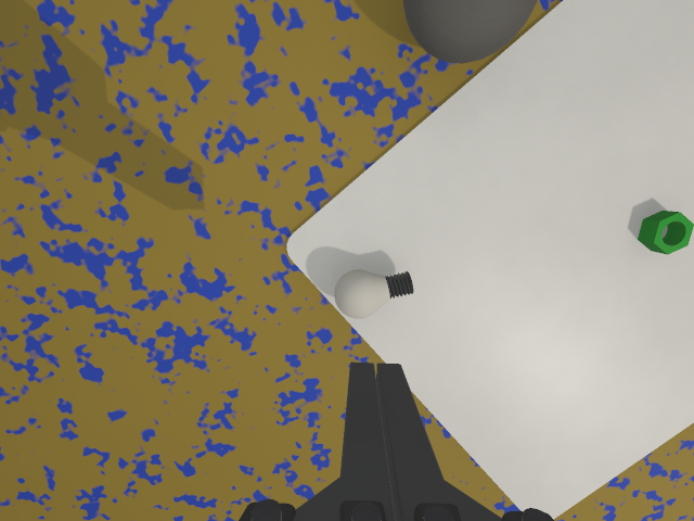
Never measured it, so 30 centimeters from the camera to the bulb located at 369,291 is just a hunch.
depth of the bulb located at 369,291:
17 centimeters
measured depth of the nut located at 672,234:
19 centimeters
